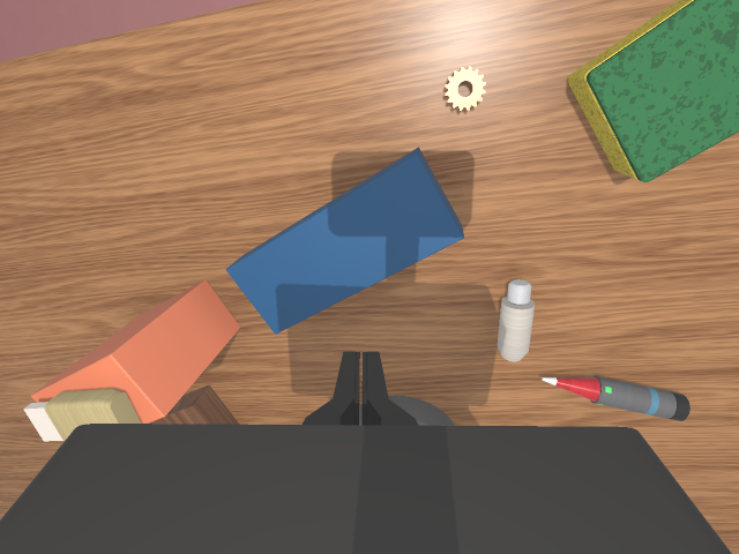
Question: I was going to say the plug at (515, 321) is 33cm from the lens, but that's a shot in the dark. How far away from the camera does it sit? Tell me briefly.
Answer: I'd say 26cm.

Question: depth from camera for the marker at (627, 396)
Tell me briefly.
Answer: About 27cm from the camera.

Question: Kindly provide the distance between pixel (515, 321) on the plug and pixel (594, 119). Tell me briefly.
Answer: I get 12cm.

